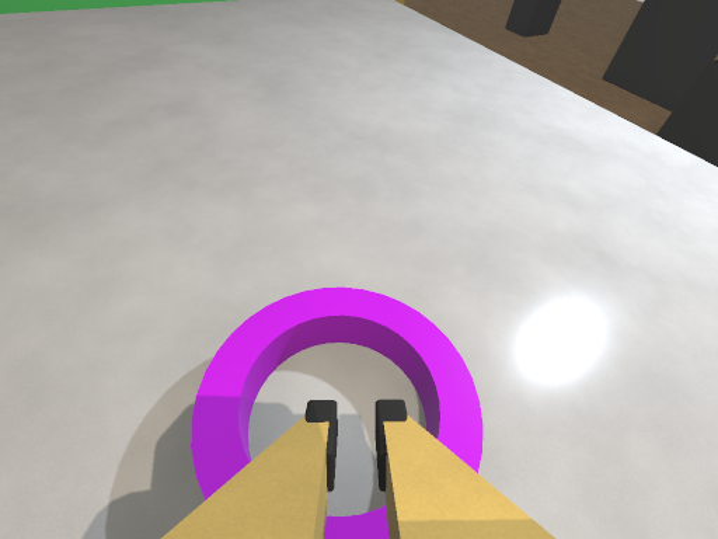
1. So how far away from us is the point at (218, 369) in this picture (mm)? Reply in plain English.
Close to 145 mm.
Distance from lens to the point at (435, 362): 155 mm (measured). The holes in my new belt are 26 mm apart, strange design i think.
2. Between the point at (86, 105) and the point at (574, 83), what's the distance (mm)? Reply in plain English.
It comes to 2410 mm.
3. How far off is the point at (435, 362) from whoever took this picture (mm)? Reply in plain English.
155 mm.
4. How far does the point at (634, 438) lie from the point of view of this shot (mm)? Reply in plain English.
The camera is 165 mm from the point at (634, 438).
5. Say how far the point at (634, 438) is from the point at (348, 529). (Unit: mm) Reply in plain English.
It comes to 135 mm.
